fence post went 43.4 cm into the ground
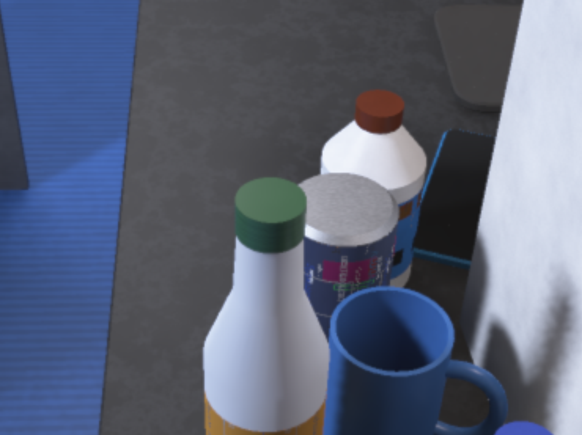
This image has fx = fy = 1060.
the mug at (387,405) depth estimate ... 56.8 cm.
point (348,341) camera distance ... 61.8 cm.
